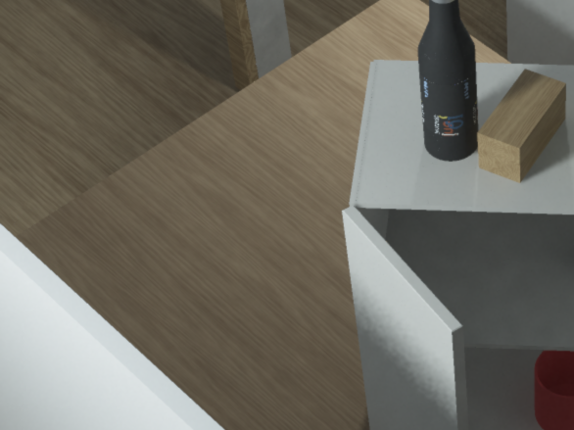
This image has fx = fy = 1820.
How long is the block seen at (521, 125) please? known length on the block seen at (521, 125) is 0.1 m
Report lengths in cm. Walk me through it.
Physical span ≈ 10.0 cm (from the question)
No estimate is needed, so the answer is 10.0 cm.
